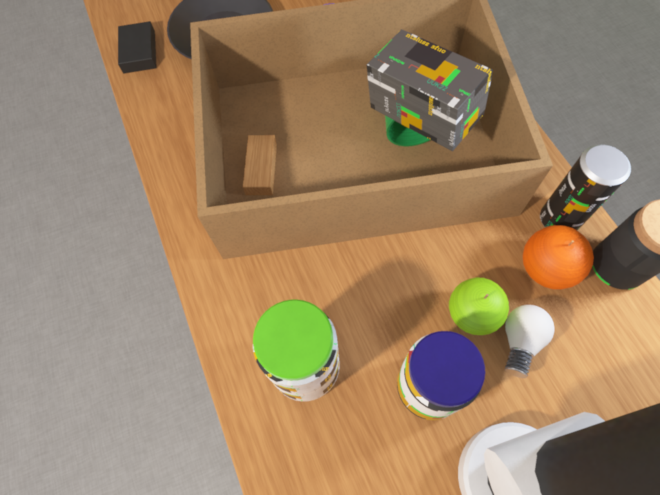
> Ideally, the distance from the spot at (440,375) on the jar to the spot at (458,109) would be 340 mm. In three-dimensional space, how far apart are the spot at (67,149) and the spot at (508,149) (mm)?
Roughly 1557 mm
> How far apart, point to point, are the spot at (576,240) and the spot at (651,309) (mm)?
Roughly 143 mm
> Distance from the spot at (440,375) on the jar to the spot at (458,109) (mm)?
Roughly 280 mm
